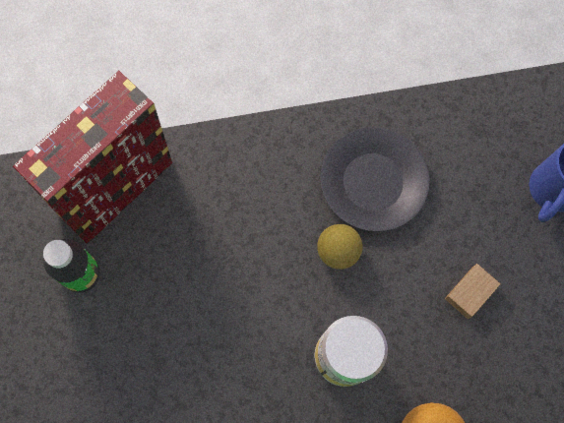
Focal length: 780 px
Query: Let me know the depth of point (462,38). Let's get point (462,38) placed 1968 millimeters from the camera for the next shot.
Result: 1906 millimeters
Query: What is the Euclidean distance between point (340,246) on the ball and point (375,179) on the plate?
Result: 127 millimeters
